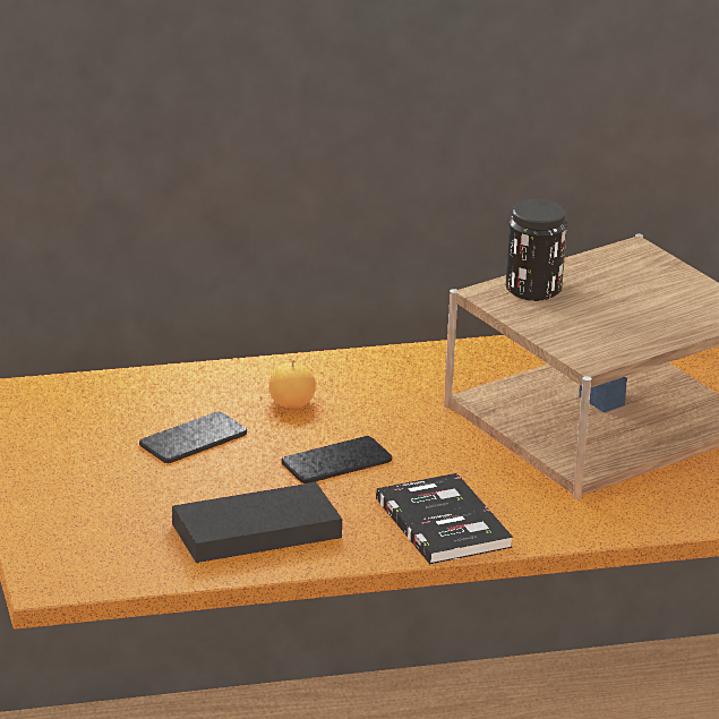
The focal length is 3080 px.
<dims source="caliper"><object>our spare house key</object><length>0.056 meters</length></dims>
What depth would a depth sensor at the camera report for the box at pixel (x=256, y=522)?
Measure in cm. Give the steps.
Real size ≈ 21.1 cm
Endpoints: (178, 535), (334, 509)
Apparent size = √((334 - 178)² + (535 - 509)²) = 158 px
Depth = focal length × real size / apparent size = 3080 × 21.1 / 158 = 411.3 cm
